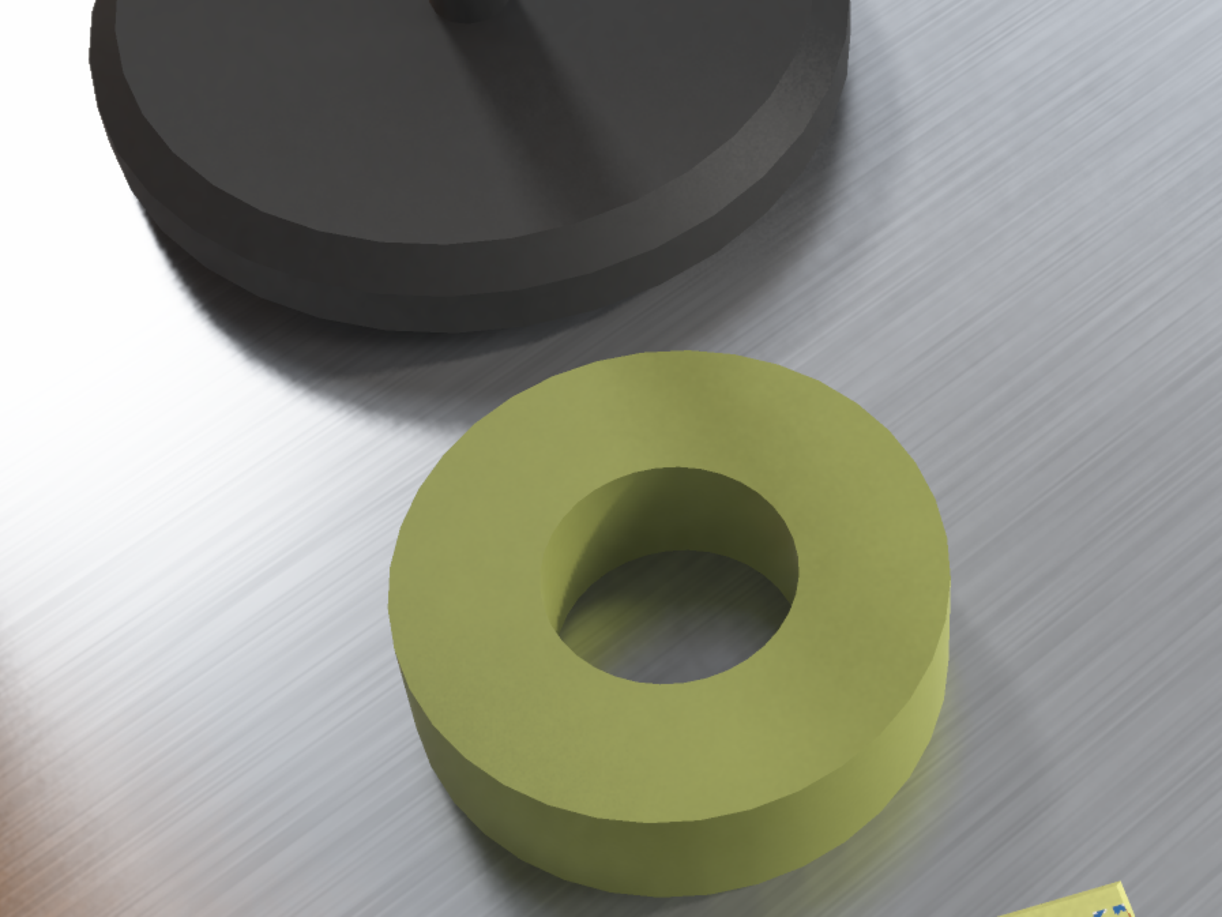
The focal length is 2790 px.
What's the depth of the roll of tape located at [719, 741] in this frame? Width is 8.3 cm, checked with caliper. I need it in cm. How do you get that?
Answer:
Real size = 8.3 cm (as stated)
Endpoints: (393, 639), (949, 608)
Apparent size = √((949 − 393)² + (639 − 608)²) = 557 px
Distance = focal length × real size ÷ apparent size = 2790 × 8.3 ÷ 557 = 41.6 cm
